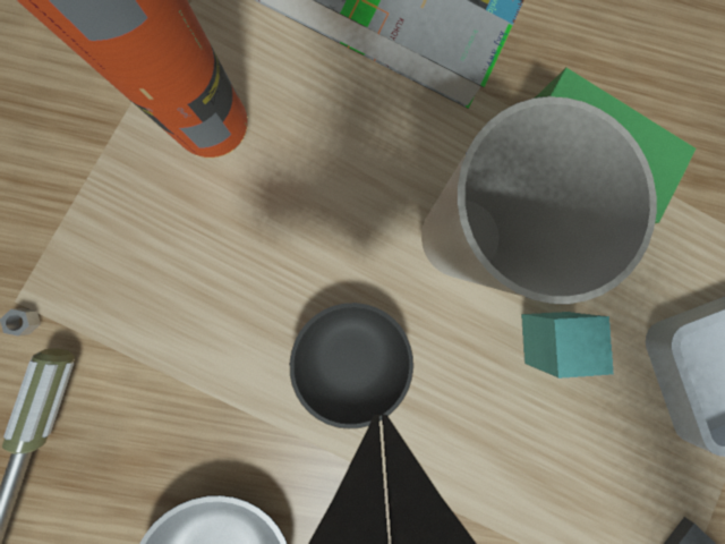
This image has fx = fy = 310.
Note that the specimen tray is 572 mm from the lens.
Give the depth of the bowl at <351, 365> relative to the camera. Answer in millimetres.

225 mm.

